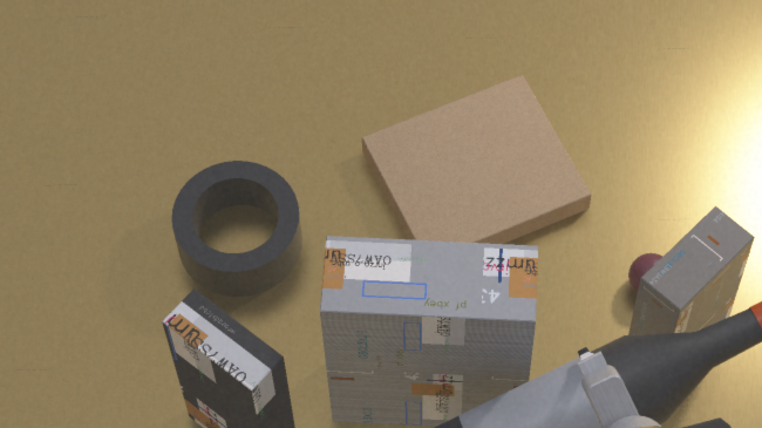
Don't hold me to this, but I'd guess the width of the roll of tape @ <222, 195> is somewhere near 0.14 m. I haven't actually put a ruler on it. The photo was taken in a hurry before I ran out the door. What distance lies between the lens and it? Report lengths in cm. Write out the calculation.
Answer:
Real span ≈ 11.0 cm
Endpoints: (175, 236), (299, 221)
Span in the image = √((299 - 175)² + (236 - 221)²) = 125 px
Focal length ≈ 1900 px
Distance = focal length · real span / span in the image = 1900 · 11.0 / 125 = 167.2 cm
